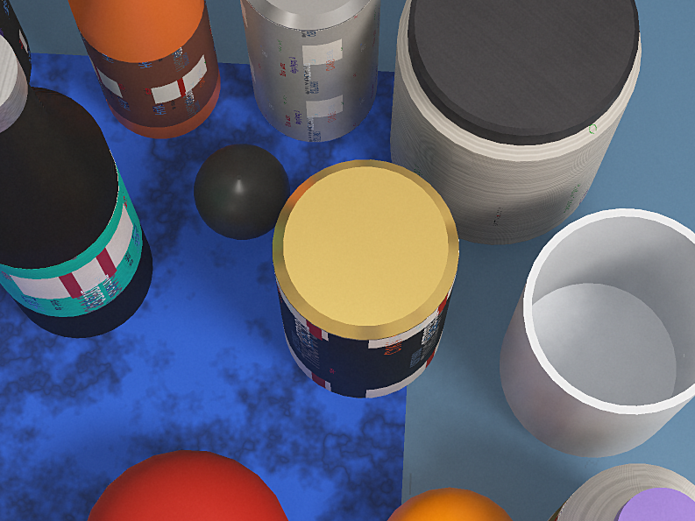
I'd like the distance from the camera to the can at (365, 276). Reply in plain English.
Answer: I'd estimate 61.8 cm.
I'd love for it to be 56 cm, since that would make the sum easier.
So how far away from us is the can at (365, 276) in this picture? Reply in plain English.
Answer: The camera is 61.8 cm from the can at (365, 276).
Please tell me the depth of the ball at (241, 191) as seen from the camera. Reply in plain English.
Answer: I'd estimate 71.3 cm.
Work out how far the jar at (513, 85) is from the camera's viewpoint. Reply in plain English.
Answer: The camera is 61.8 cm from the jar at (513, 85).
